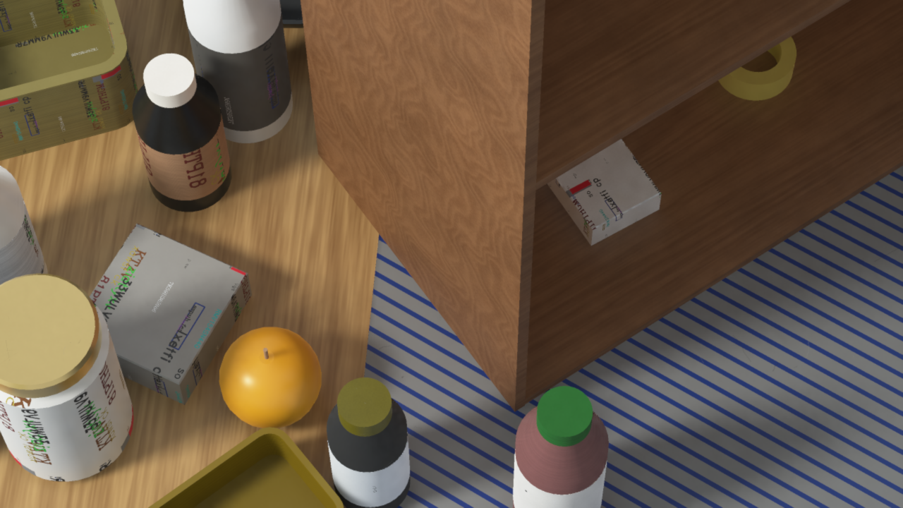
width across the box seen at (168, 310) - 0.08 meters
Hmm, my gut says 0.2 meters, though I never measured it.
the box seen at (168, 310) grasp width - 0.08 meters
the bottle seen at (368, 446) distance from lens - 1.27 meters
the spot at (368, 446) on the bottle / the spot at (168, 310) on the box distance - 0.18 meters
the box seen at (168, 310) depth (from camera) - 1.38 meters
